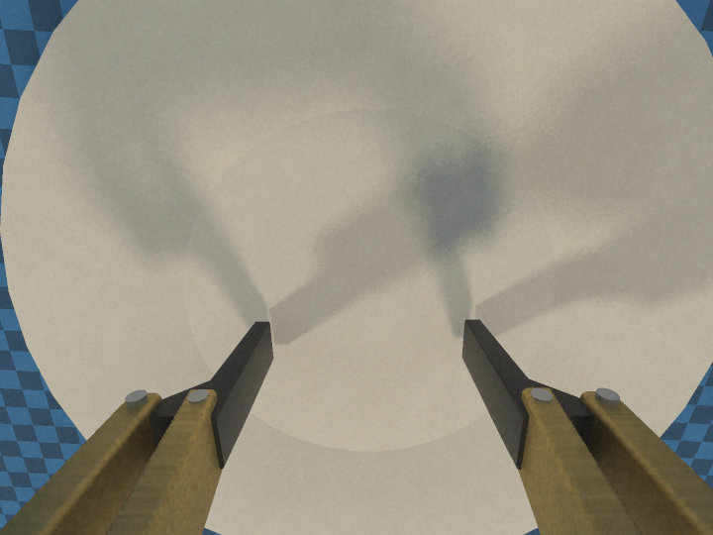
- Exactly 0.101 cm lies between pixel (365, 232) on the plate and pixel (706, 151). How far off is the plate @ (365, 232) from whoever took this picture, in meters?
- It's about 0.122m away.
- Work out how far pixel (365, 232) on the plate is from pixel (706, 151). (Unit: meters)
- It looks closer to 0.101m, so I'd double-check that 0.101 cm.
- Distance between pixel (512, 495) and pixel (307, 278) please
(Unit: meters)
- Around 0.126m, point to point.
